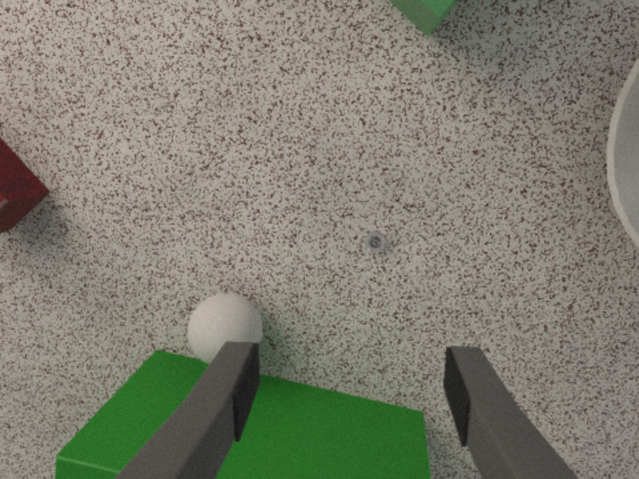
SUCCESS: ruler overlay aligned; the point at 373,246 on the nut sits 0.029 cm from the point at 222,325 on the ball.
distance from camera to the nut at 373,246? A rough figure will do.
26 cm
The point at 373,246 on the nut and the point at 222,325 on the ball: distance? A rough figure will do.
It looks closer to 9 cm, so I'd double-check that 0.029 cm.
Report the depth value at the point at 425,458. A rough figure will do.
25 cm
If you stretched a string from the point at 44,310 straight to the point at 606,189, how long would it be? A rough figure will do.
33 cm
